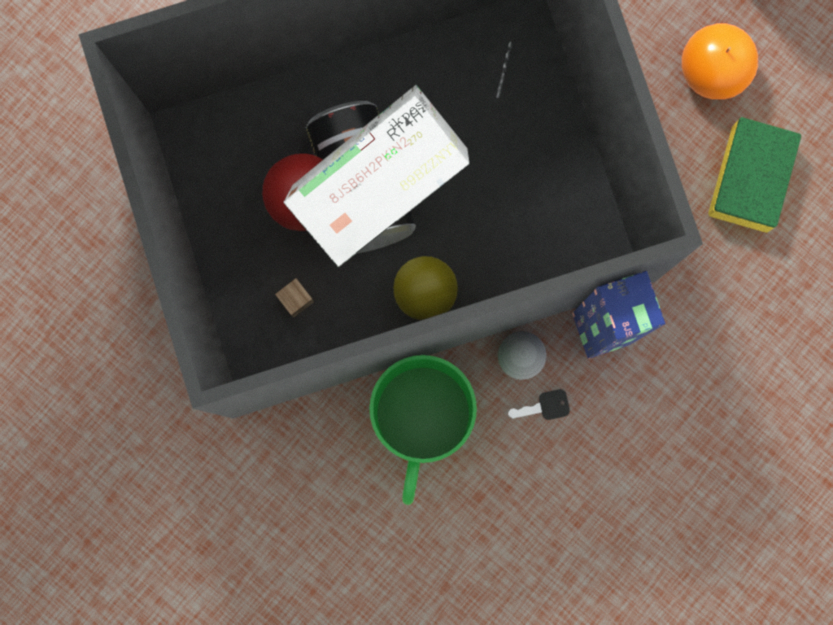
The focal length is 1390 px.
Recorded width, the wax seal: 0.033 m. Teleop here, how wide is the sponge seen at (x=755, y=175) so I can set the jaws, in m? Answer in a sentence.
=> I'd estimate 0.06 m.
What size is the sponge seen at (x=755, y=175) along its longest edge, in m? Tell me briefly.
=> 0.092 m end to end.
